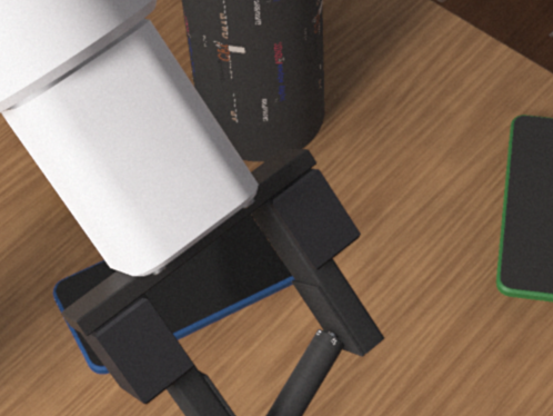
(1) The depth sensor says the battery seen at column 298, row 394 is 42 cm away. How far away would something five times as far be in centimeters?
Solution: 210 cm.
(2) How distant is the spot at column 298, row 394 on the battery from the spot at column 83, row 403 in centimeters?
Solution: 37.9 cm.
